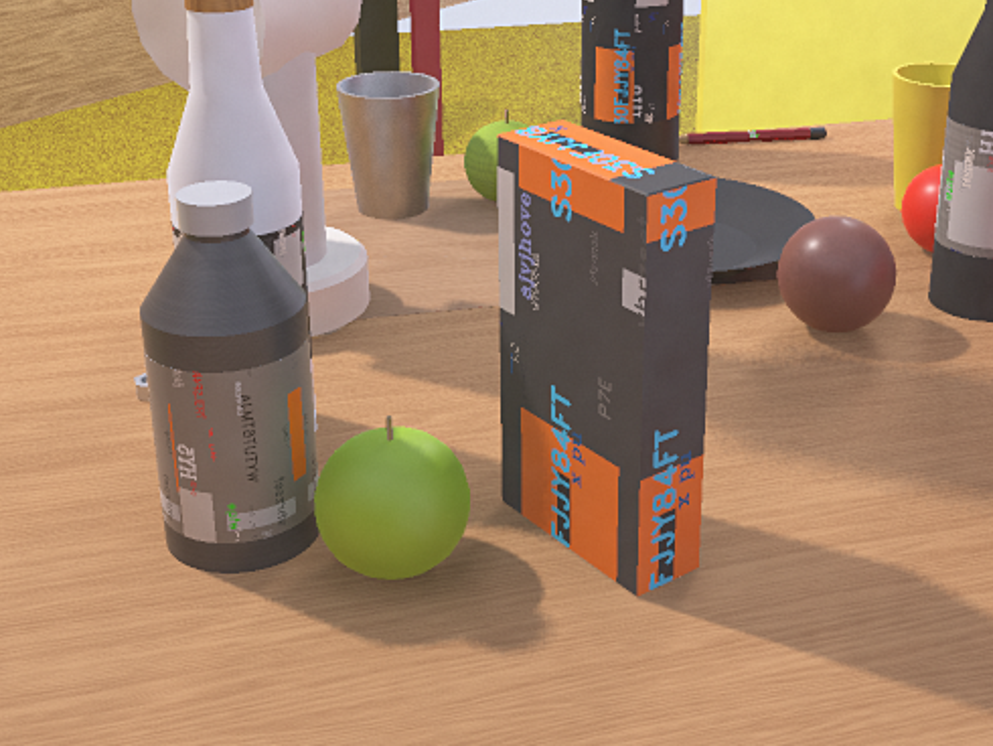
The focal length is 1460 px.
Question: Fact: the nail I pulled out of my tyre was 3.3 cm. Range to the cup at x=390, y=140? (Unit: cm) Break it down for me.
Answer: Physical size ≈ 5.7 cm
Edge pixels: (347, 144), (432, 144)
Size in the image = 432 - 347 = 85 px
Distance from the camera = focal length × physical size / size in the image = 1460 × 5.7 / 85 = 97.9 cm
